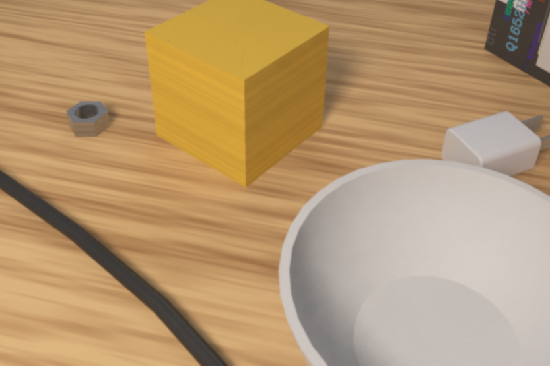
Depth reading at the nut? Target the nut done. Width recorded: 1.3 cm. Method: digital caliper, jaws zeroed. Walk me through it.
True size = 1.3 cm (your figure)
Edges: (68, 122), (107, 115)
Size in pixels = sqrt((107 - 68)^2 + (122 - 115)^2) = 40 px
Focal length: about 640 px
Depth = focal length * true size / size in pixels = 640 * 1.3 / 40 = 20.8 cm
